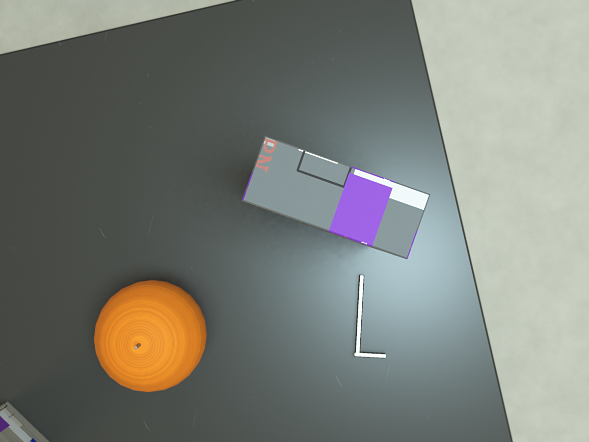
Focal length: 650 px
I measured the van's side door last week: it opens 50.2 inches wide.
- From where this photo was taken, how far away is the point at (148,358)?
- 17 inches
